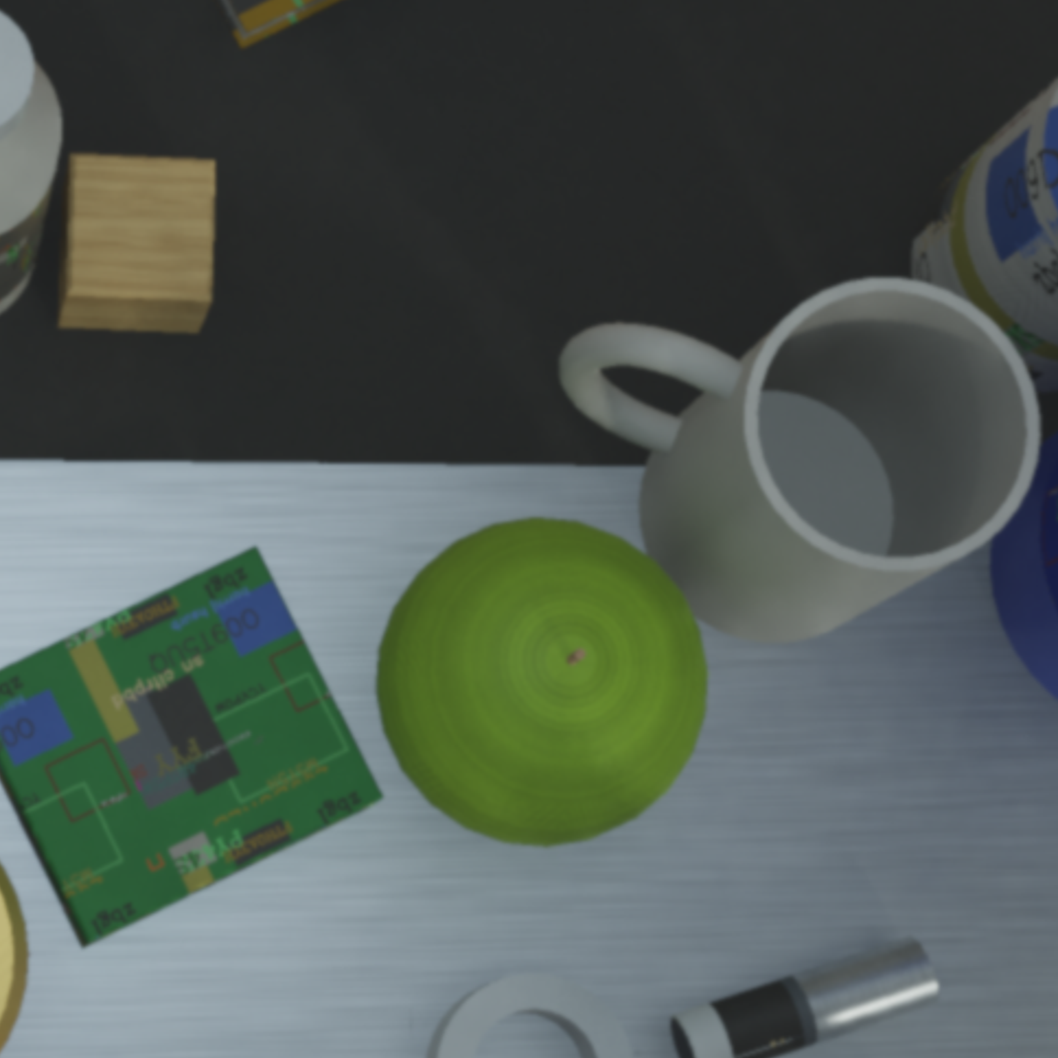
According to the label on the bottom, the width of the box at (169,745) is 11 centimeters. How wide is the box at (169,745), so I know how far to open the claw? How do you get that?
Physical span = 11.0 cm (from the question)
Answer: 11.0 cm
